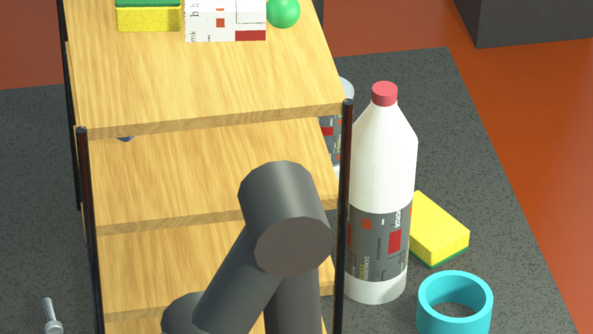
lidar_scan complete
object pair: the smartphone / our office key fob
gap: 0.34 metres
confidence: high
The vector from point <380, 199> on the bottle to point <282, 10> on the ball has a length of 0.29 metres.
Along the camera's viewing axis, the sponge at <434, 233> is 2 metres out.
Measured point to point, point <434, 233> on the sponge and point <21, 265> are 0.54 metres apart.
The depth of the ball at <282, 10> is 1.67 metres.
